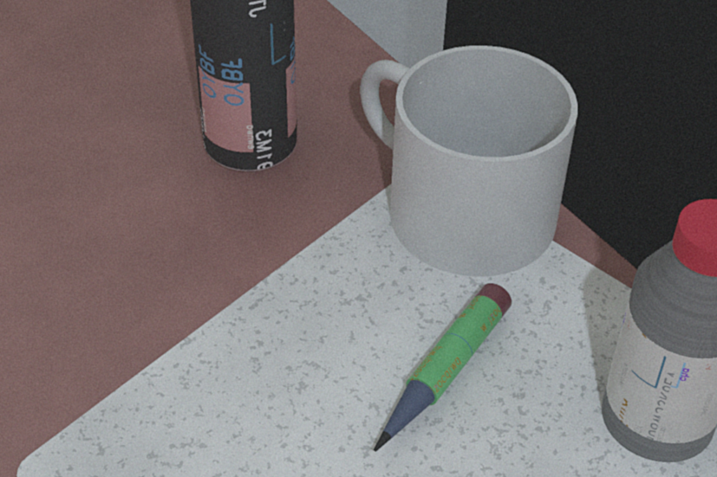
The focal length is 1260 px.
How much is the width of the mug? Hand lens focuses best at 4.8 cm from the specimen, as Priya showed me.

My estimate is 8.9 cm.

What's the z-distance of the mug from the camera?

That's 59.9 cm.

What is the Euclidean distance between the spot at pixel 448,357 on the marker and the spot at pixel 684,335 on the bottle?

About 11.9 cm, straight-line.

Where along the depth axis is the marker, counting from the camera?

The depth is 58.2 cm.

